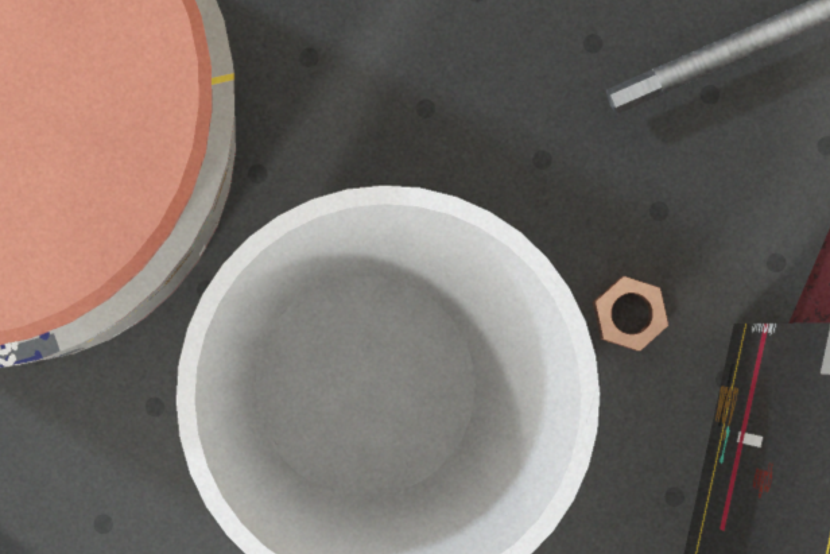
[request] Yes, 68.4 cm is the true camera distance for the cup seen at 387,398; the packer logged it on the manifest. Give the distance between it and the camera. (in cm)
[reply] 68.4
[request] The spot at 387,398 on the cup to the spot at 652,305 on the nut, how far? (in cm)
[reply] 5.5
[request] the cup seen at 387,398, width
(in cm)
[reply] 7
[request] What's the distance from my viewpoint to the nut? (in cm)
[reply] 68.2
